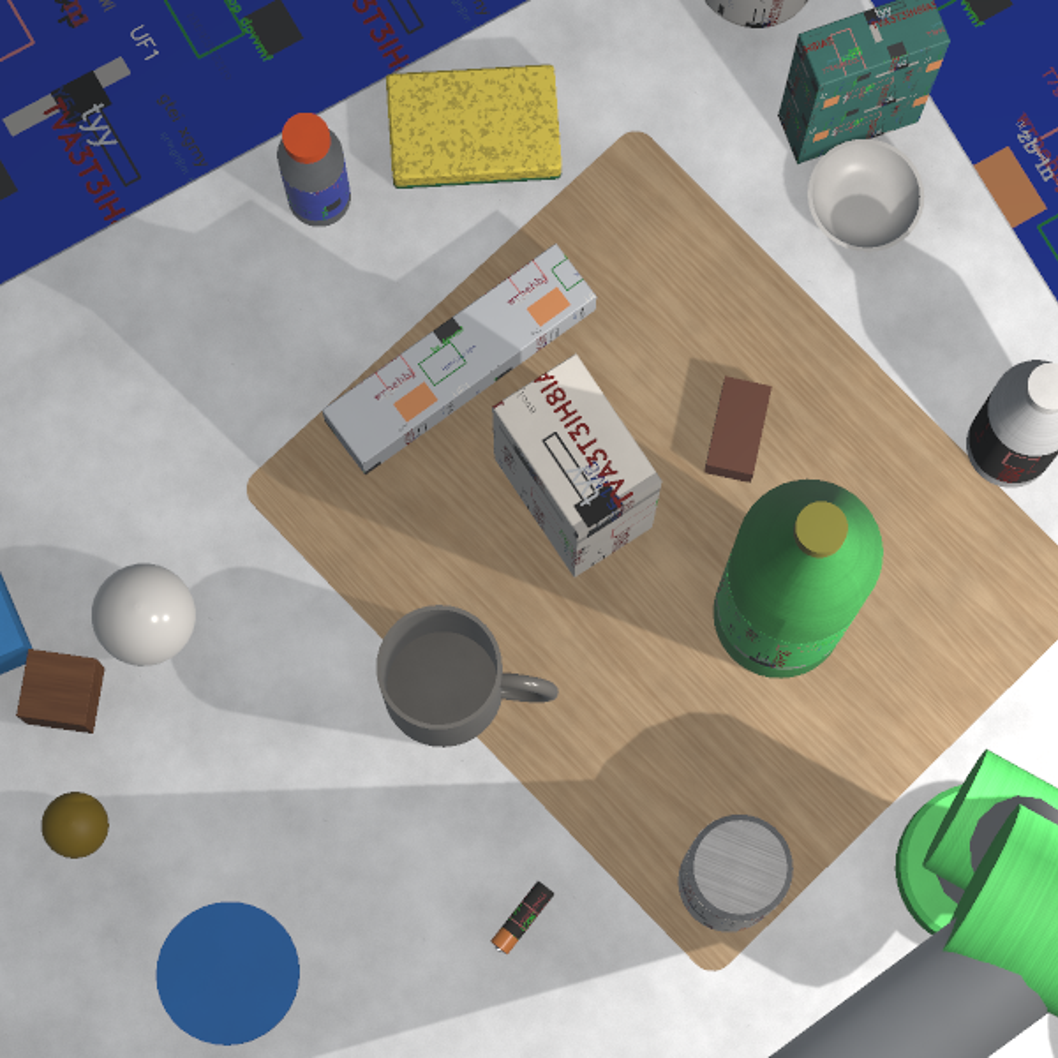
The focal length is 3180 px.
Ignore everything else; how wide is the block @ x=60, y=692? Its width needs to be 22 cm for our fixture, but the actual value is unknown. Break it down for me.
Distance from the camera ≈ 204.4 cm
Endpoints: (21, 684), (99, 697)
Apparent span = √((99 − 21)² + (697 − 684)²) = 79 px
True span = distance from the camera × apparent span / focal length = 204.4 × 79 / 3180 = 5.1 cm
